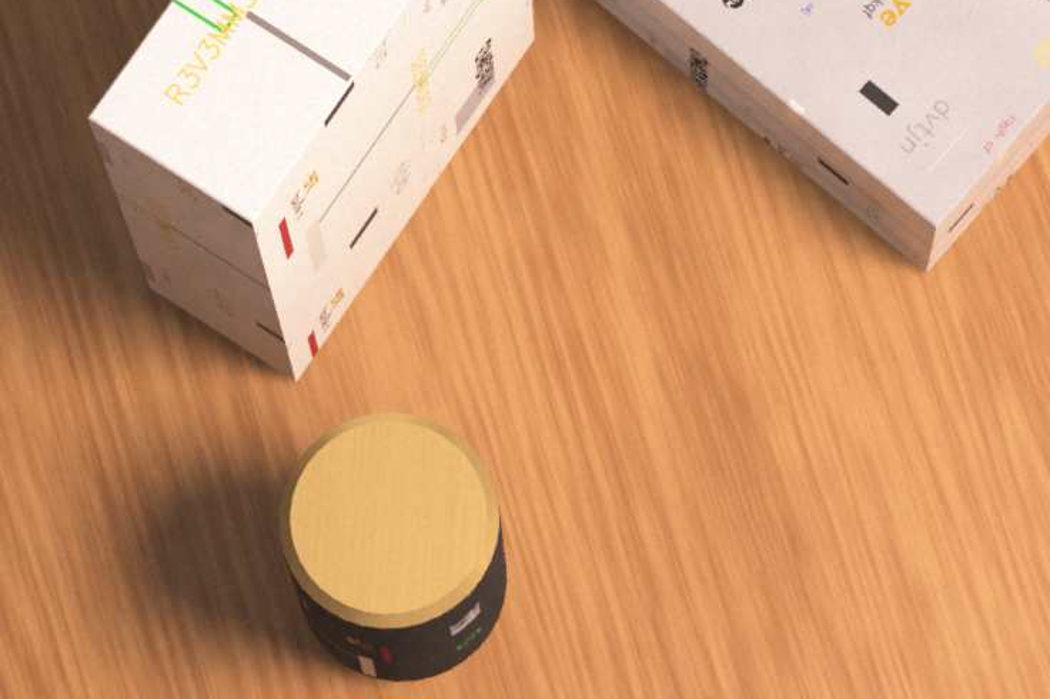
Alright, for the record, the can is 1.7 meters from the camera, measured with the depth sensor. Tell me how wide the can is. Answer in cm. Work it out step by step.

Depth = 170.0 cm, as given
Opposite edges: (289, 568), (500, 526)
Size in pixels = sqrt((500 - 289)^2 + (568 - 526)^2) = 215 px
Focal length: about 5070 px
Actual size = depth * size in pixels / focal length = 170.0 * 215 / 5070 = 7.2 cm
